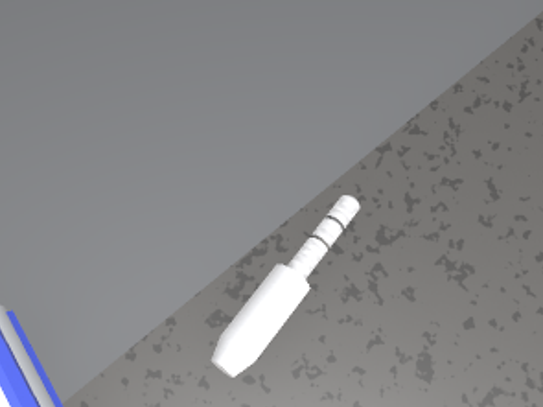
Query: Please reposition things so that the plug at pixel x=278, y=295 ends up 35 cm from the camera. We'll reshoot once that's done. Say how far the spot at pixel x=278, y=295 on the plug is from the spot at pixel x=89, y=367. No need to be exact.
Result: Approximately 6 cm
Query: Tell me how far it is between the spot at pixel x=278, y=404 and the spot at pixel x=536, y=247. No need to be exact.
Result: Approximately 9 cm
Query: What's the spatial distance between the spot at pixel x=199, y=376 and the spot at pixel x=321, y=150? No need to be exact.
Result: Approximately 8 cm
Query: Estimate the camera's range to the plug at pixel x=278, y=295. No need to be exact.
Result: Approximately 16 cm
